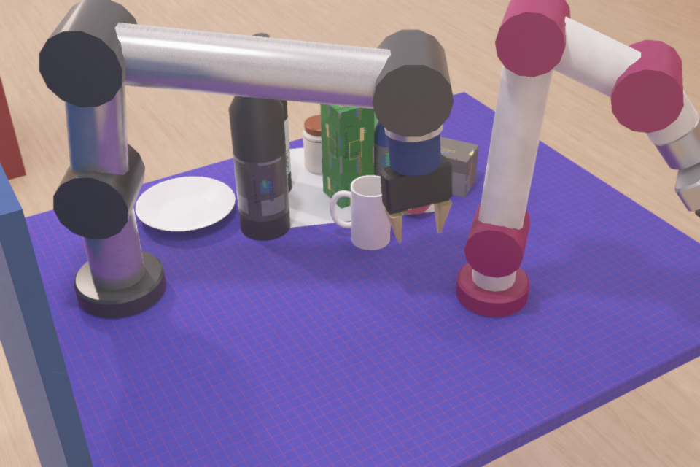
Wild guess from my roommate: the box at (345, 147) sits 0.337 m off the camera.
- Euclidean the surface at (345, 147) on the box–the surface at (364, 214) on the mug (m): 0.143
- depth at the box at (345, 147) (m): 1.509
